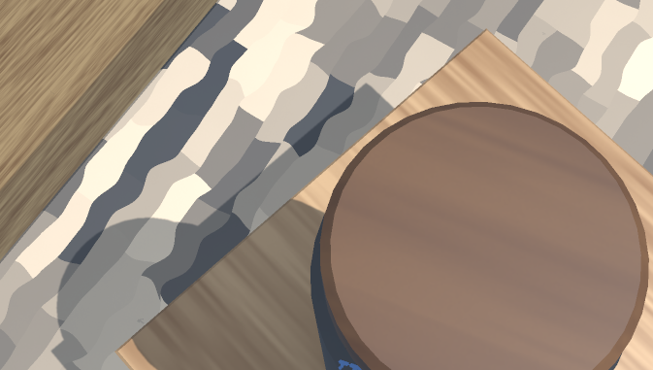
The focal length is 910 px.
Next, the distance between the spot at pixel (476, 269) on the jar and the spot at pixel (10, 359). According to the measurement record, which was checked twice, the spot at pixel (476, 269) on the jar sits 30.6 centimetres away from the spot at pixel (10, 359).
30.6 centimetres
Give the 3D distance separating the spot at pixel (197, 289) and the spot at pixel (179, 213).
13.1 centimetres
